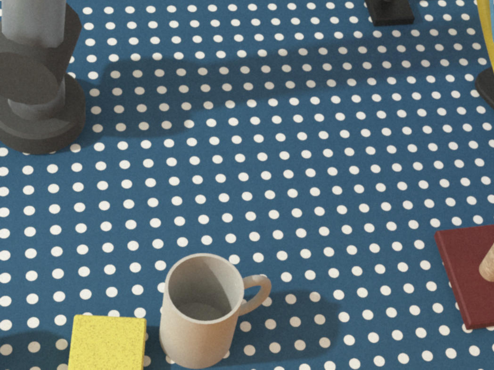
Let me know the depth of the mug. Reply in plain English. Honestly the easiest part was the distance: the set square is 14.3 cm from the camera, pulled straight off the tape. Its depth is about 96.8 cm.
